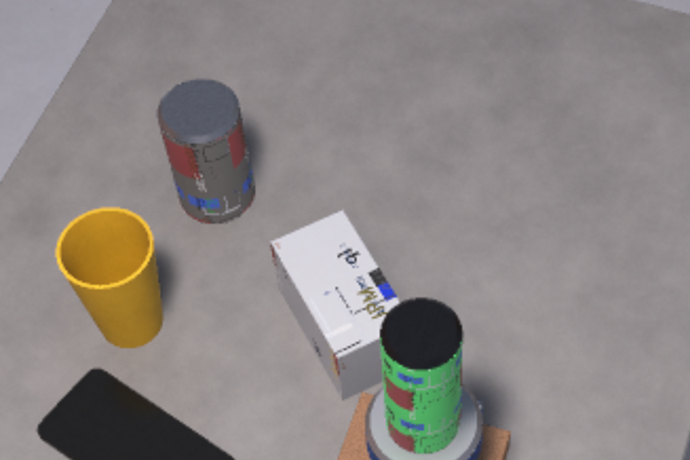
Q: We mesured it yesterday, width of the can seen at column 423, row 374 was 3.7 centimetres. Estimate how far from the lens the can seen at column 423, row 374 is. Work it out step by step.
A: True size = 3.7 cm (from the question)
Edge pixels: (382, 375), (461, 375)
Apparent size = 461 - 382 = 79 px
Focal length ≈ 1450 px
Depth = focal length · true size / apparent size = 1450 · 3.7 / 79 = 67.9 cm
